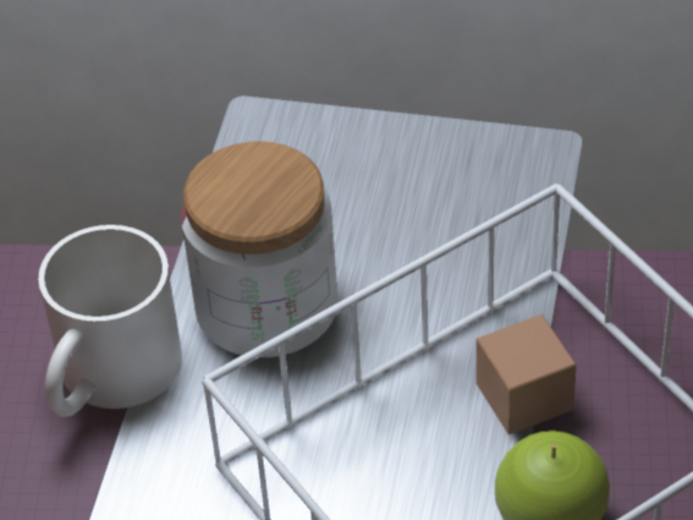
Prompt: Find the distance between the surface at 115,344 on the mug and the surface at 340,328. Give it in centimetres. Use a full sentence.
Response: The Euclidean distance from the surface at 115,344 on the mug to the surface at 340,328 measures 15.1 centimetres.

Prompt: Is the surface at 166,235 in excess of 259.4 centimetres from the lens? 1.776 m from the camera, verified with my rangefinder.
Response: nope

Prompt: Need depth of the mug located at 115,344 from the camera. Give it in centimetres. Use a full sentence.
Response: The camera sees the mug located at 115,344 at a depth of 120.5 centimetres.

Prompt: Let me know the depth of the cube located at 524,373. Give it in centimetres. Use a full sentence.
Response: In camera coordinates, the cube located at 524,373 has a depth of 119.6 centimetres.

